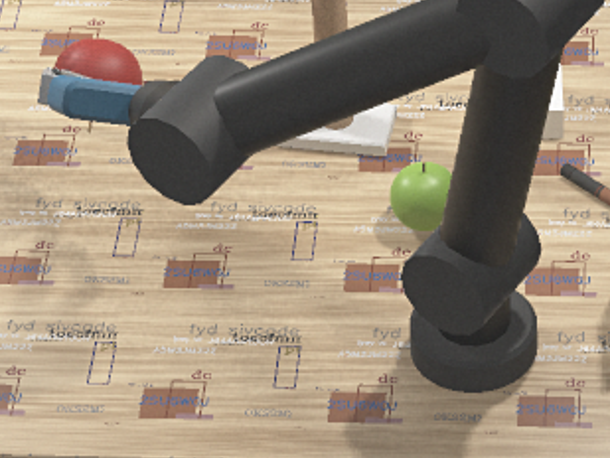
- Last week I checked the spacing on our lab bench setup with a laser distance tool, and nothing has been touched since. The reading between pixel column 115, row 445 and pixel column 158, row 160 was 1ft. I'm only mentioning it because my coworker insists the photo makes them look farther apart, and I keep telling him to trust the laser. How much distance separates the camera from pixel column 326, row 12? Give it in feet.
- Pixel column 326, row 12 has a depth from the camera of 9.7ft.
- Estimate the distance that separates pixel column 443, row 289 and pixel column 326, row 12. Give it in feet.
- Pixel column 443, row 289 and pixel column 326, row 12 are 1.1ft apart.
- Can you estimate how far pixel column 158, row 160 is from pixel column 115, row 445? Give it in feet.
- As the crow flies, pixel column 115, row 445 to pixel column 158, row 160 is 1ft.
